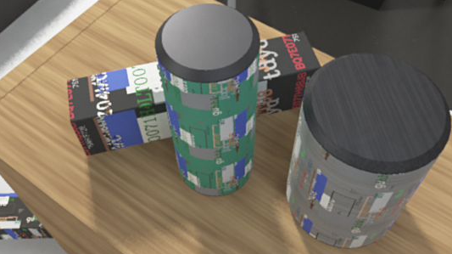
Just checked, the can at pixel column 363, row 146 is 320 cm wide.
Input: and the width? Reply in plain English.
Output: That 320 cm doesn't fit this picture. I'd estimate 7.2 cm.
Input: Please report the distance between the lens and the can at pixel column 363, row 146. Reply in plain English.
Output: The can at pixel column 363, row 146 sits about 22.8 cm away.
